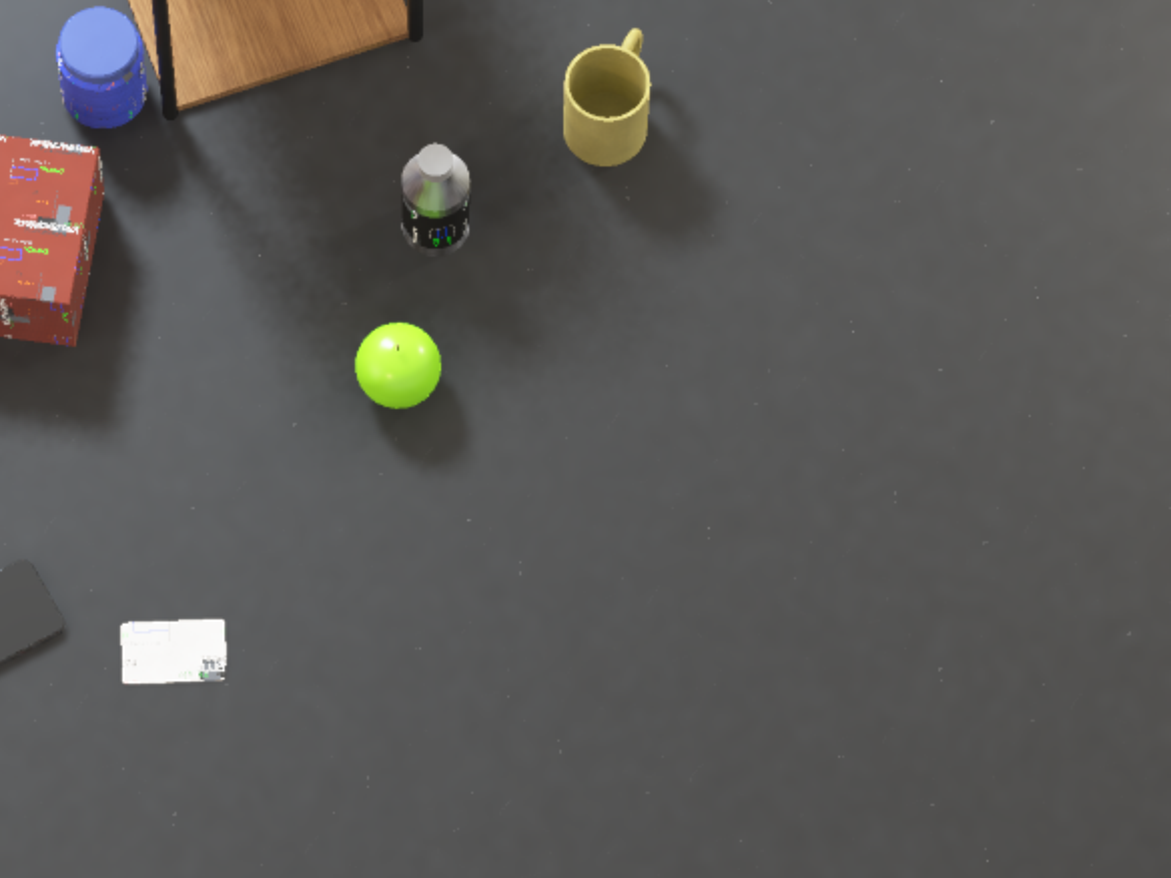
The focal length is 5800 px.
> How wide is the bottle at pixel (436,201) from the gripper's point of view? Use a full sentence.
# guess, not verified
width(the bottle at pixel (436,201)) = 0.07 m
Edge to edge, the bottle at pixel (436,201) spans 0.06 m.
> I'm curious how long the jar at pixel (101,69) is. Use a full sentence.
Along its longest axis, the jar at pixel (101,69) measures 0.11 m.
